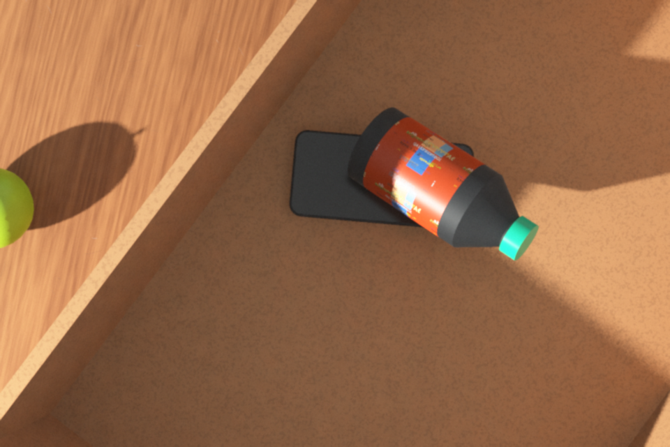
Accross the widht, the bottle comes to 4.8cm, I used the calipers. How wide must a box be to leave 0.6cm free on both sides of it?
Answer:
6cm
